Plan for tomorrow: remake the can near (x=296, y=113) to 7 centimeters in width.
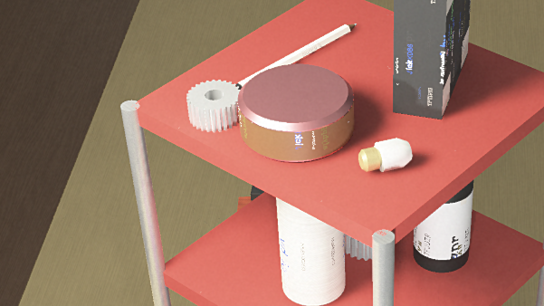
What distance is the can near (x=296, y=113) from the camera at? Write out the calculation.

True span: about 8.3 cm
Edge pixels: (238, 113), (353, 113)
Span in pixels = 353 - 238 = 115 px
Focal length: about 1220 px
Distance from the camera = focal length * true span / span in pixels = 1220 * 8.3 / 115 = 88.1 cm
